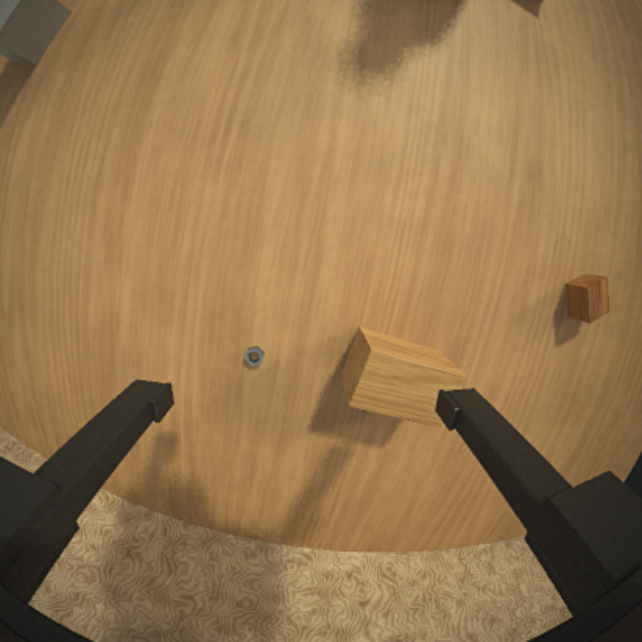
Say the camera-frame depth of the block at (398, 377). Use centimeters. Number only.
14

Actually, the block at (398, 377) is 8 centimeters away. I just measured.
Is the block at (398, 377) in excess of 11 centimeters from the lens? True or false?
False

